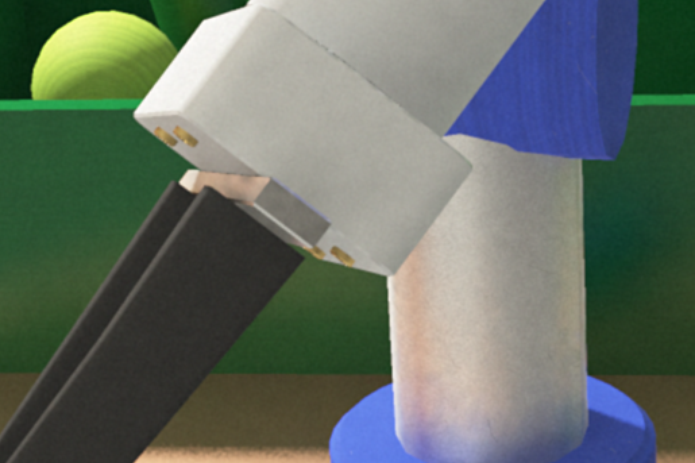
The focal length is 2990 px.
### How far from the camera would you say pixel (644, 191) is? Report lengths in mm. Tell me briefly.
That's 1208 mm.

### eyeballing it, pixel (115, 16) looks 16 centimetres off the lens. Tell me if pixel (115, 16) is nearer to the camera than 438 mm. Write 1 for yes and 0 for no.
0

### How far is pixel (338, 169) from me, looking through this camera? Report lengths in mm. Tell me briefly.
Depth: 520 mm.

